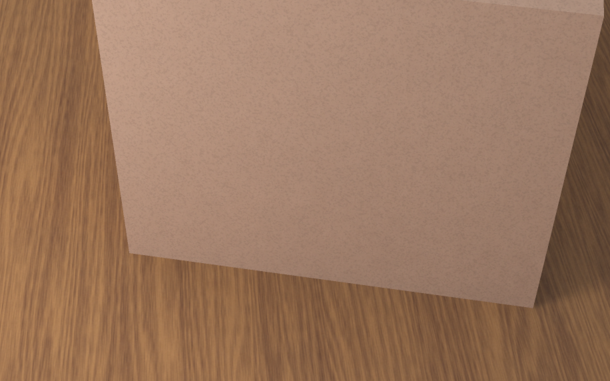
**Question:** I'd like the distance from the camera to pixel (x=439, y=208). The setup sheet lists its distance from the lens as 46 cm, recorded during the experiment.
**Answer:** That's 46 cm.

